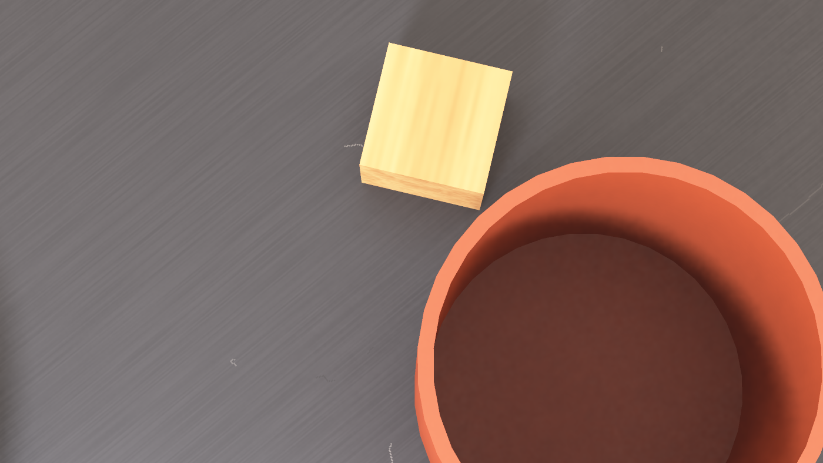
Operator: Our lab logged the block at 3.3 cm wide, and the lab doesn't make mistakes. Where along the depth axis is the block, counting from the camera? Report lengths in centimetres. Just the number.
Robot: 58.8
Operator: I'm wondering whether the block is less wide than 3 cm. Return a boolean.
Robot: False
